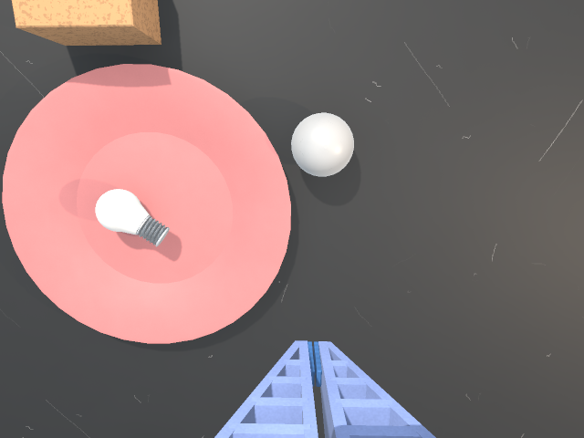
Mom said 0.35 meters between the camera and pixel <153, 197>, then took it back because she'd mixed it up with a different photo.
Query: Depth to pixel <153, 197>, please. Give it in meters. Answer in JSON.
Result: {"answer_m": 0.29}
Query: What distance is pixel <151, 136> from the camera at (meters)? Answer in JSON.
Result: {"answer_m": 0.28}
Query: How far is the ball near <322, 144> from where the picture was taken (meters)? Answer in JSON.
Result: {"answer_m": 0.245}
